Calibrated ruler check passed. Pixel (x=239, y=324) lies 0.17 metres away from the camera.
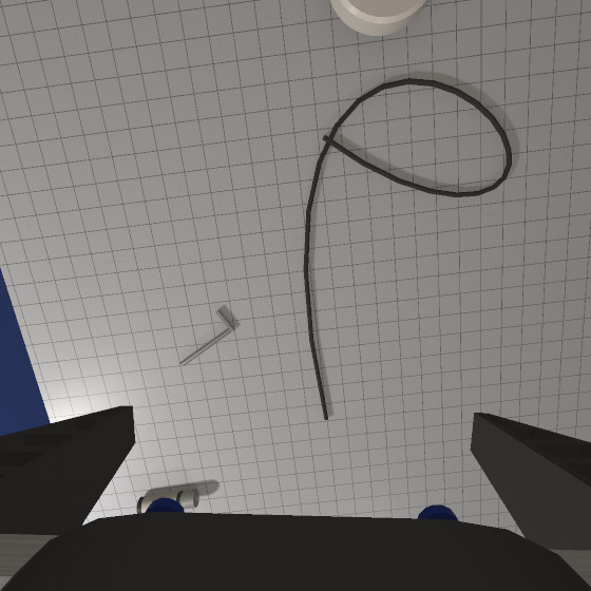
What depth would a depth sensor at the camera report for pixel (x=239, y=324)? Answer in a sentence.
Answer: The depth of pixel (x=239, y=324) is 0.17 metres.
